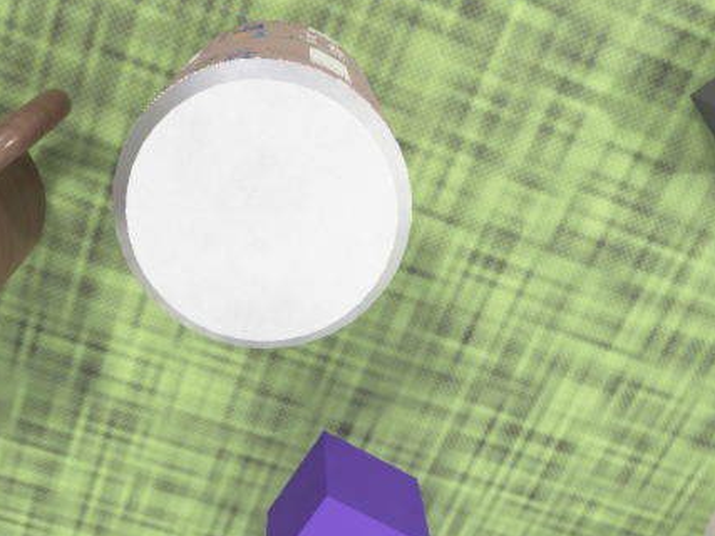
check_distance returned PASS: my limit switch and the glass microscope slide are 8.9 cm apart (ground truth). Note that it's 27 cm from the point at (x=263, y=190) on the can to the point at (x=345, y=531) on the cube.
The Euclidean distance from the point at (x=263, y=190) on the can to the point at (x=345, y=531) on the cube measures 27 cm.
